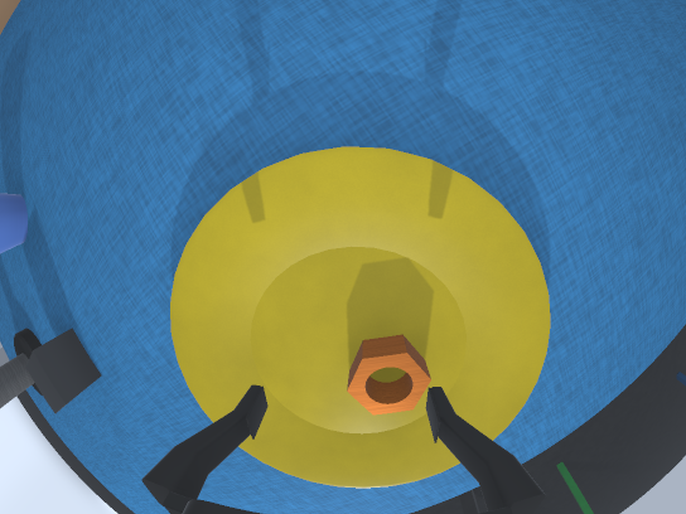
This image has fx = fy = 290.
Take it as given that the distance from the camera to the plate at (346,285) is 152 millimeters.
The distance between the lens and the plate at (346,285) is 152 millimeters.
